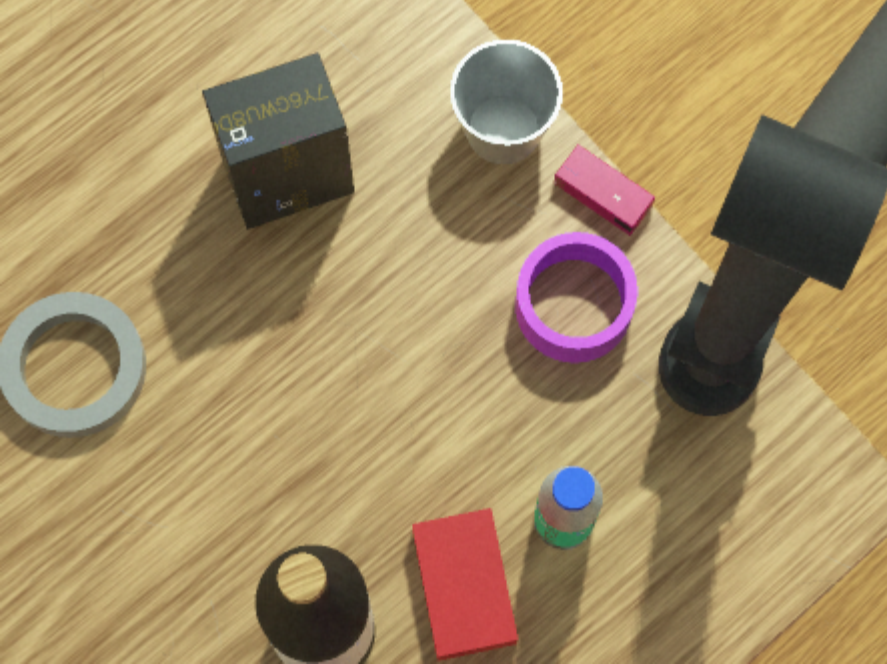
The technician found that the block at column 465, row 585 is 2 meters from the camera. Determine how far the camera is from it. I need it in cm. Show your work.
Distance ≈ 200.0 cm (from the question)
There's nothing to calculate: the depth is 200.0 cm.
